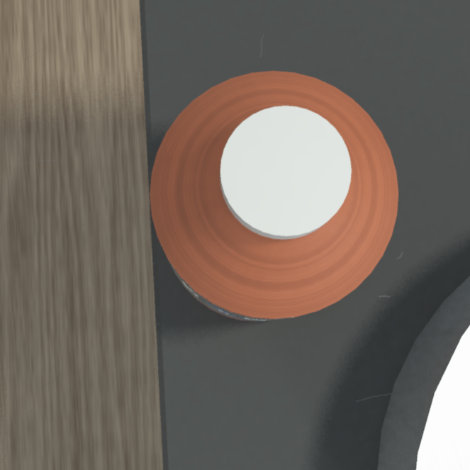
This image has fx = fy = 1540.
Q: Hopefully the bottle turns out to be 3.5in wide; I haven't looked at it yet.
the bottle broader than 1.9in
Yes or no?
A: yes
